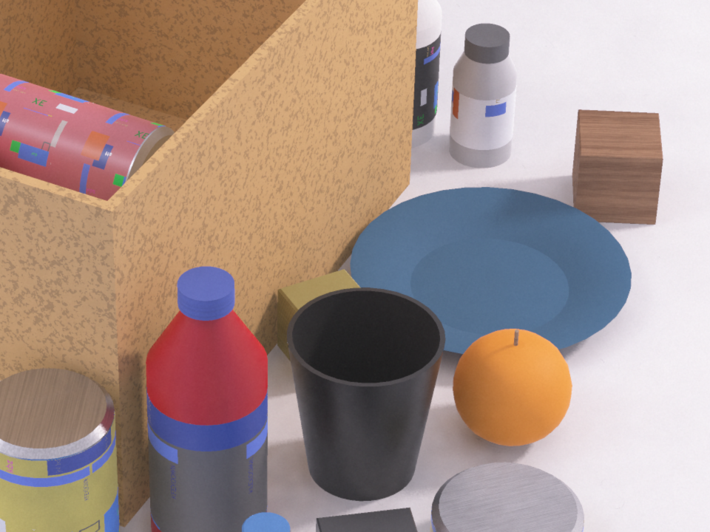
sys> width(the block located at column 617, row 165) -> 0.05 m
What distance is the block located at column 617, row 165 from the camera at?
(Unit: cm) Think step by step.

True size = 5.0 cm (as stated)
Endpoints: (573, 165), (661, 169)
Size in the image = √((661 - 573)² + (169 - 165)²) = 88 px
Focal length ≈ 2580 px
Distance from the camera = focal length × true size / size in the image = 2580 × 5.0 / 88 = 146.6 cm
